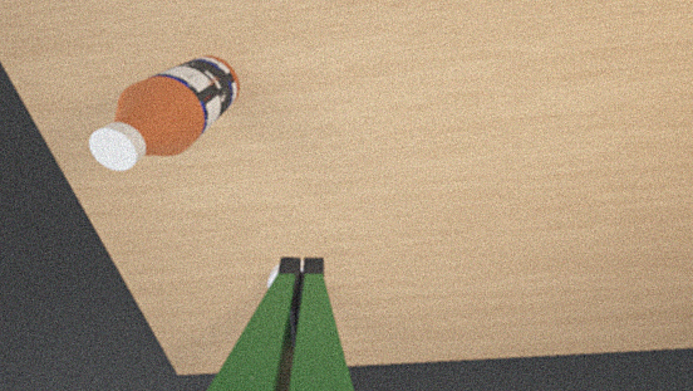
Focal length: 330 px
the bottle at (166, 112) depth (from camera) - 24.8 cm
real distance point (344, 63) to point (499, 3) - 17.5 cm
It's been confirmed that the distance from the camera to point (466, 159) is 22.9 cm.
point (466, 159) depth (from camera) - 22.9 cm
